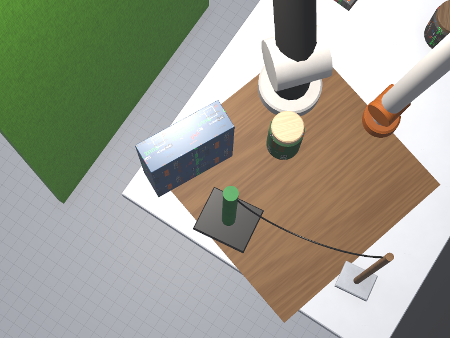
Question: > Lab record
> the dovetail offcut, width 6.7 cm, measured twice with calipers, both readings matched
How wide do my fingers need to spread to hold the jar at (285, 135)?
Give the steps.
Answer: Depth: about 152.1 cm
Opposite edges: (269, 129), (301, 141)
Size in the image = sqrt((301 - 269)^2 + (141 - 129)^2) = 34 px
Focal length: about 830 px
Physical size = depth * size in the image / focal length = 152.1 * 34 / 830 = 6.2 cm
